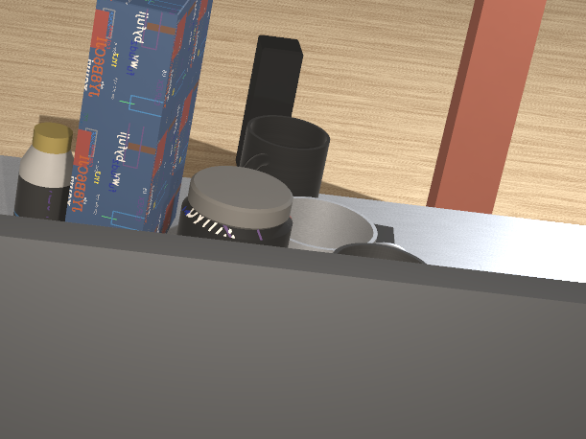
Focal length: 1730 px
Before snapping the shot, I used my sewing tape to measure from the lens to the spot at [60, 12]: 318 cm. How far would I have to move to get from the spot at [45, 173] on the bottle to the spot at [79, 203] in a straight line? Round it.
5 cm

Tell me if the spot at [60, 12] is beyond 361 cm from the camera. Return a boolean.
false

